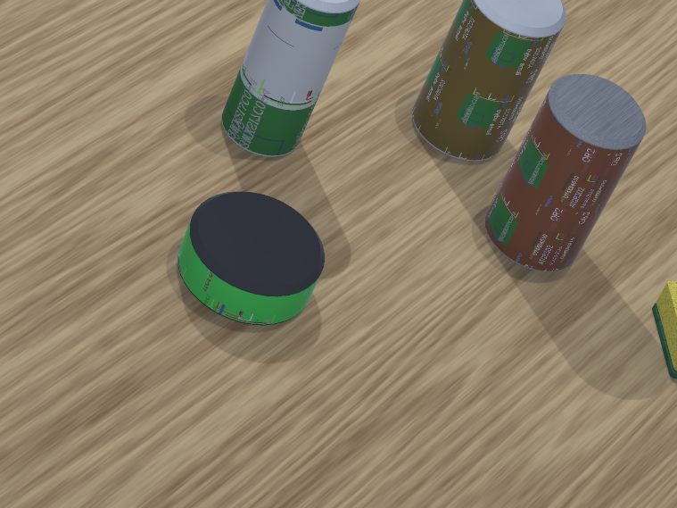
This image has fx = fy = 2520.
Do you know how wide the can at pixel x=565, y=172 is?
6cm
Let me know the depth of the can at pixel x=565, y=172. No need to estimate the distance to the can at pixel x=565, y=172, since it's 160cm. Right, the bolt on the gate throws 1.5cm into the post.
160cm
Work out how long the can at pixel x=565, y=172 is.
14cm
